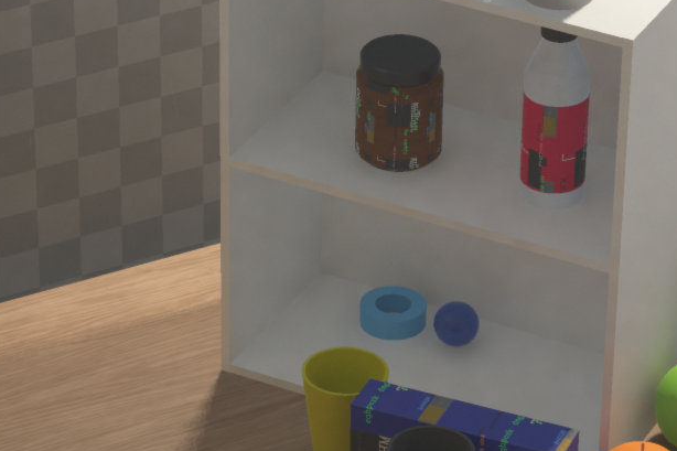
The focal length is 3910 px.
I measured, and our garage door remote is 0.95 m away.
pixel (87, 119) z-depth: 3.48 m
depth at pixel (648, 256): 3.18 m
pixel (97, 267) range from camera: 3.56 m
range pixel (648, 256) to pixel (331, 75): 0.36 m
